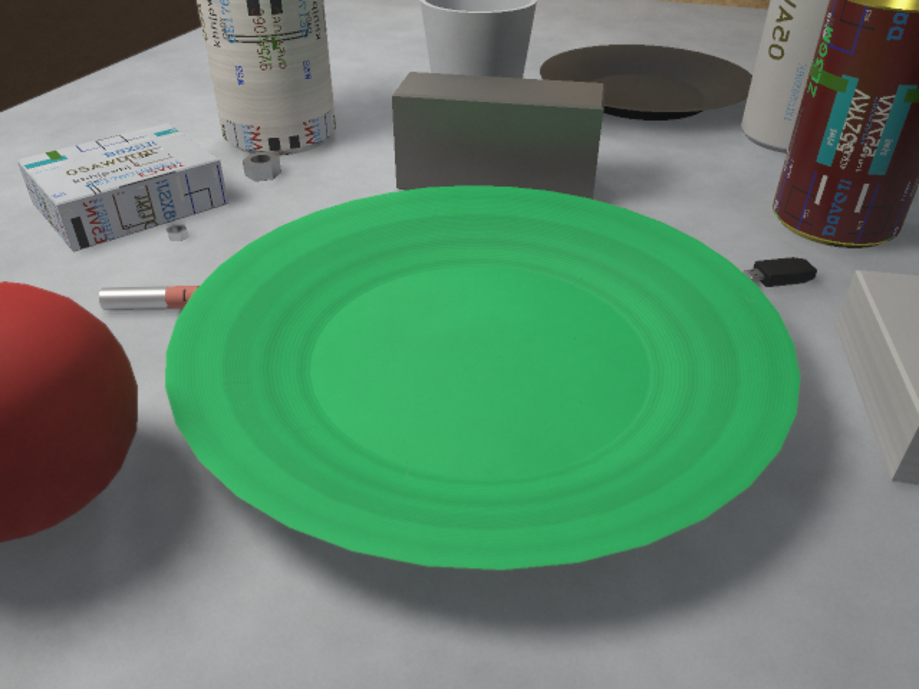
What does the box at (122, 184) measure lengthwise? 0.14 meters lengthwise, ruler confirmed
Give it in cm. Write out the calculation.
True size ≈ 14.0 cm, as given
No estimate is needed, so the answer is 14.0 cm.
